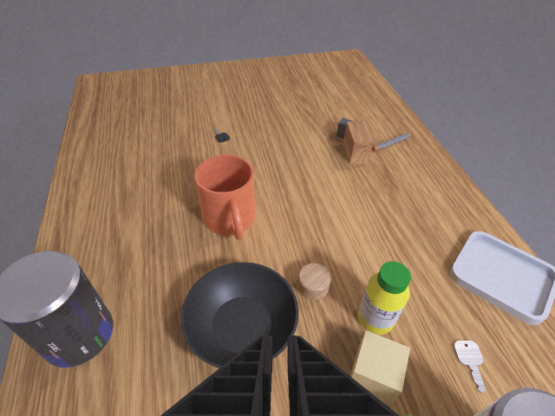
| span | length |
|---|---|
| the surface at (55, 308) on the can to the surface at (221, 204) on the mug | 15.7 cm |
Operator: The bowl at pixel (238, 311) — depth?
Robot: Around 32.2 cm
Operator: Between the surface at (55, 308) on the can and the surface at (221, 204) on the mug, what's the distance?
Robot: 15.7 cm
